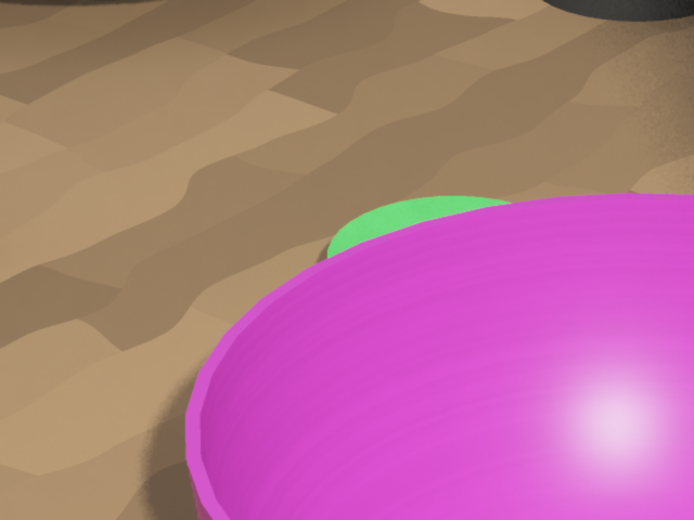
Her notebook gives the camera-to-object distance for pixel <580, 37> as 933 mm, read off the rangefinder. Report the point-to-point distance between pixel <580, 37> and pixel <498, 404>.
301 mm

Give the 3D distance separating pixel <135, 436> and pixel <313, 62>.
232 mm

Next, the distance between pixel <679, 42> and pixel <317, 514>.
350 mm

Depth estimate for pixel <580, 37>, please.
933 mm

